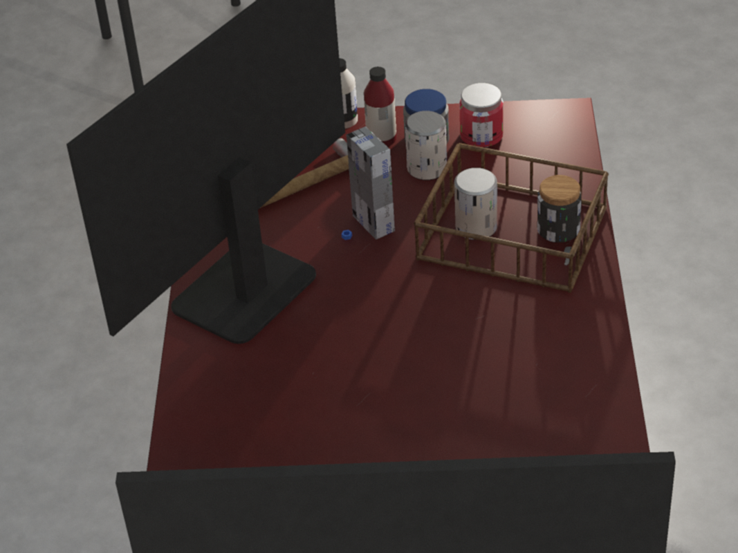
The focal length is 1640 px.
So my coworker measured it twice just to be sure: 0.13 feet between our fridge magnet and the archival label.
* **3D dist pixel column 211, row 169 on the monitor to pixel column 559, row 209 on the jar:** 2 feet
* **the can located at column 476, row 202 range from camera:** 9.3 feet
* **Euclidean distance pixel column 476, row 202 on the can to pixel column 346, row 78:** 1.4 feet
